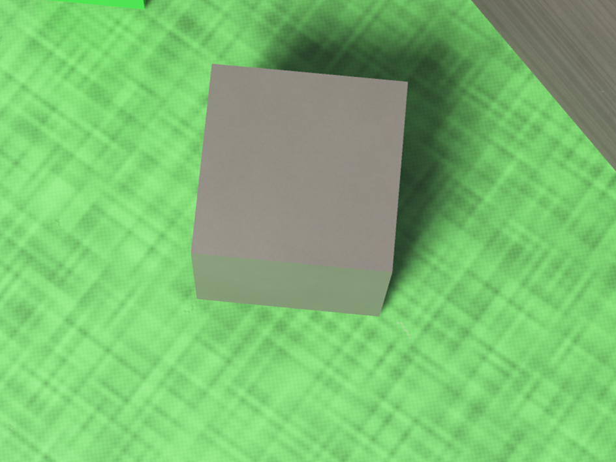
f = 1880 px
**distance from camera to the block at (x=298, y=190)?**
551 millimetres

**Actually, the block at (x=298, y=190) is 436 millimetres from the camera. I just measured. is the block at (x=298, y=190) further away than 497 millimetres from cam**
no

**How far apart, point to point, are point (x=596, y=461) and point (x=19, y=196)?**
161 millimetres

